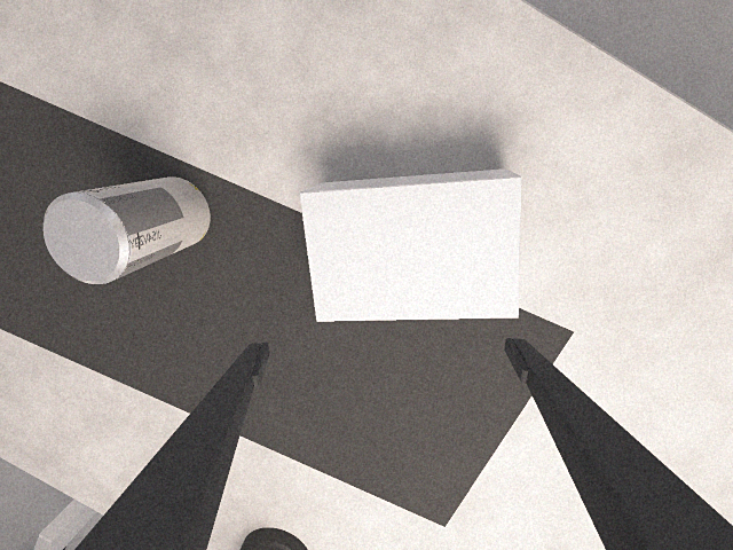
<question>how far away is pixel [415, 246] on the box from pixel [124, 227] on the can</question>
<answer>about 8 inches</answer>
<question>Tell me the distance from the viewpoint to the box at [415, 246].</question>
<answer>about 12.3 inches</answer>
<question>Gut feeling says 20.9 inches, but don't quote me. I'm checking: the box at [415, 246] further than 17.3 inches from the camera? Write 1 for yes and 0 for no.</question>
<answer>0</answer>
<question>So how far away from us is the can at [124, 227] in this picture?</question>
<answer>about 11.4 inches</answer>
